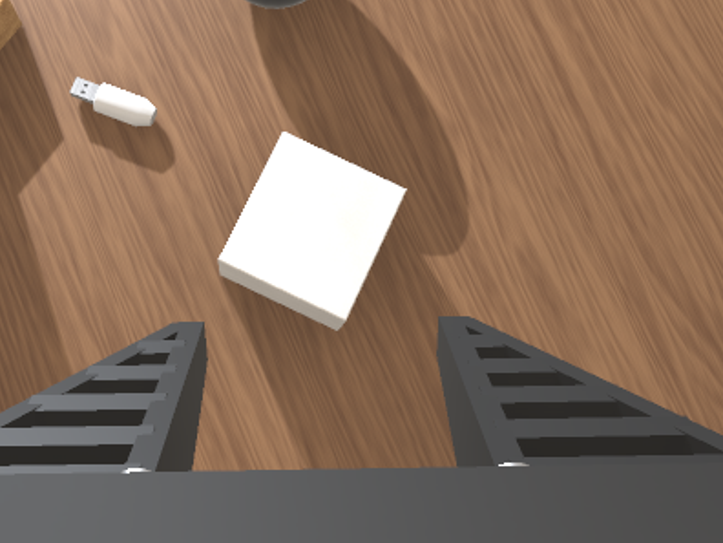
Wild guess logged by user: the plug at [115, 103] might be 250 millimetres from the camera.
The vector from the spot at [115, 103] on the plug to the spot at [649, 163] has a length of 251 millimetres.
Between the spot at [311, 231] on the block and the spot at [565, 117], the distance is 145 millimetres.
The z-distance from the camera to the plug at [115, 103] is 376 millimetres.
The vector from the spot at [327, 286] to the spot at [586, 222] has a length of 135 millimetres.
